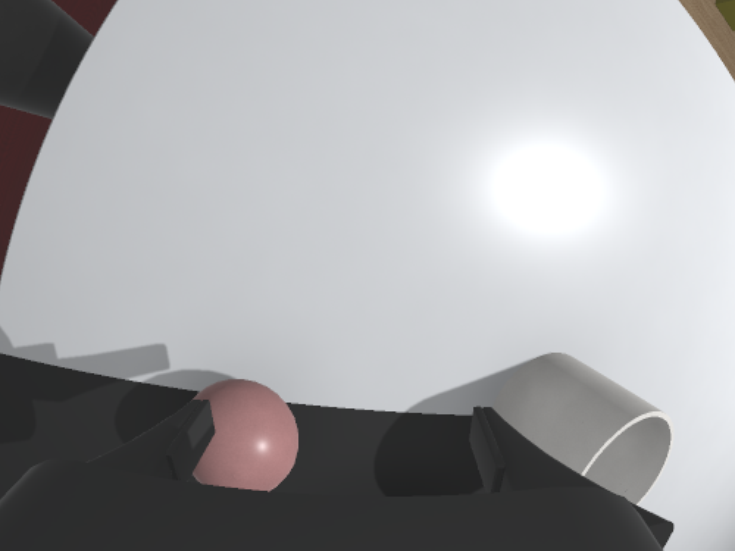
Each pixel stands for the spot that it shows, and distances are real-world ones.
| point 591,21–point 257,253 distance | 24.6 cm |
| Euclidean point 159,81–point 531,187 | 20 cm |
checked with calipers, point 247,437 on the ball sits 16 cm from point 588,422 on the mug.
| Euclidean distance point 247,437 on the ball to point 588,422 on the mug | 16 cm |
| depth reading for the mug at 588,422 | 18 cm |
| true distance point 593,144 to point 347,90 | 15.2 cm |
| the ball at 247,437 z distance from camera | 15.8 cm |
